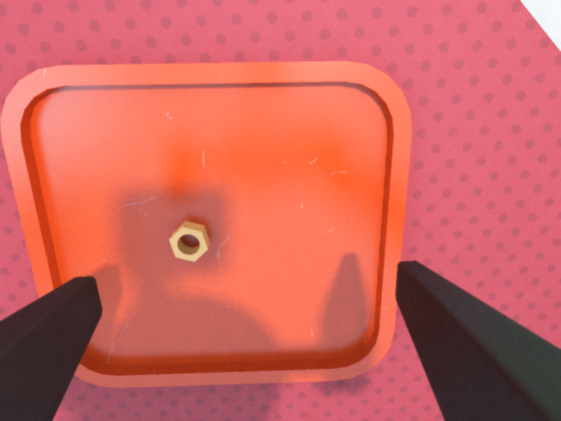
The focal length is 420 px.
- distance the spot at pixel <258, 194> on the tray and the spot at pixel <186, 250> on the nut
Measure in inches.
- 1.8 inches
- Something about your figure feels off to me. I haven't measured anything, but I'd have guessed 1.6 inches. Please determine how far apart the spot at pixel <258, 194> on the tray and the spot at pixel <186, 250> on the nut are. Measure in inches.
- 1.8 inches
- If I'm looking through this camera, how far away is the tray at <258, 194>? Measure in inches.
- 7.8 inches
